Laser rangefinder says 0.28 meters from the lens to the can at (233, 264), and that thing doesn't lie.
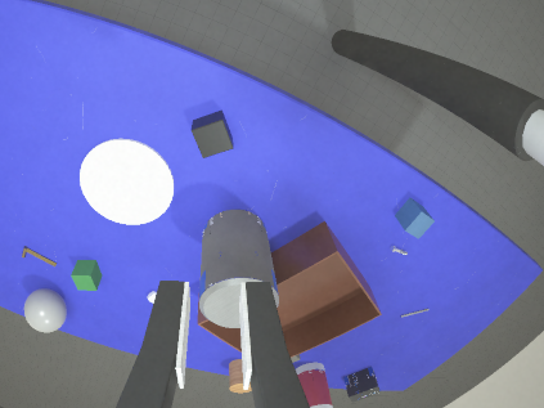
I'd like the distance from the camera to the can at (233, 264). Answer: 0.28 meters.
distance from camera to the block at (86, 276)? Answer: 0.346 meters.
